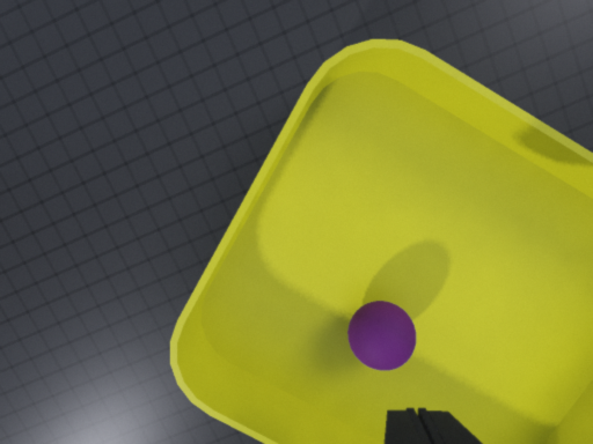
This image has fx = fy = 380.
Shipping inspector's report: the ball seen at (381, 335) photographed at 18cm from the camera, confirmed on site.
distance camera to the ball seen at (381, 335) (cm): 18
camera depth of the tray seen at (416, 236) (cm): 21
